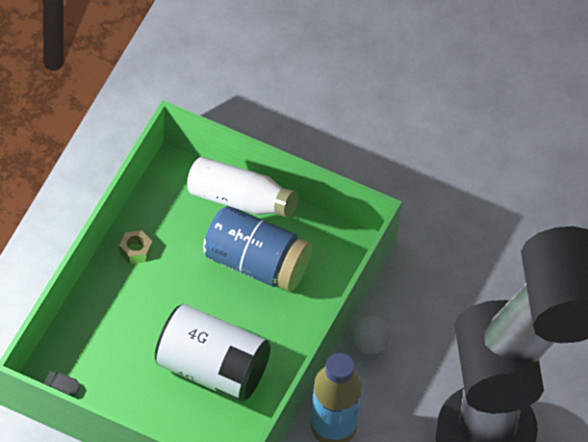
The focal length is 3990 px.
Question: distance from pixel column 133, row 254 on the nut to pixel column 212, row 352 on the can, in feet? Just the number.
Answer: 0.6

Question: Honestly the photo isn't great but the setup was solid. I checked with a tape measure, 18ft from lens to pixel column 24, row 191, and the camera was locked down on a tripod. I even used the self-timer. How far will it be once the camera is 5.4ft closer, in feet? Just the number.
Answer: 12.6

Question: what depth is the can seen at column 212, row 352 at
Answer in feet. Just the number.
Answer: 14.5

